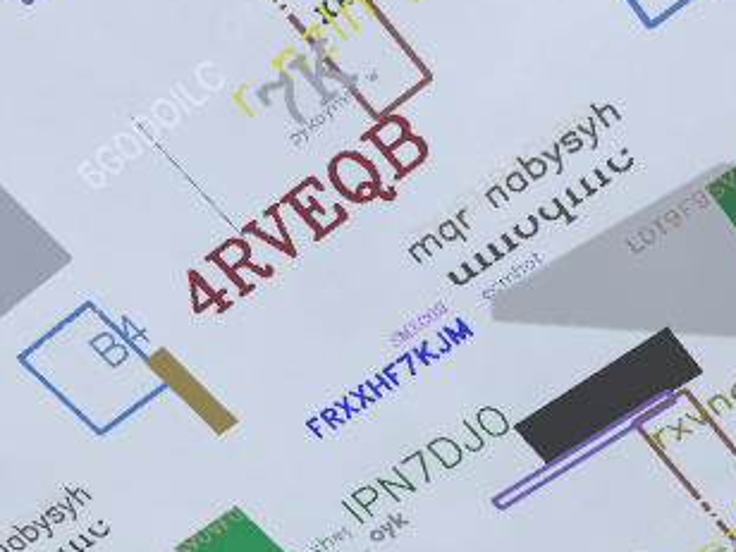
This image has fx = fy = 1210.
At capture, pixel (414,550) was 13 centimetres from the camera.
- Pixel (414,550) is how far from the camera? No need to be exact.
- 13 centimetres.
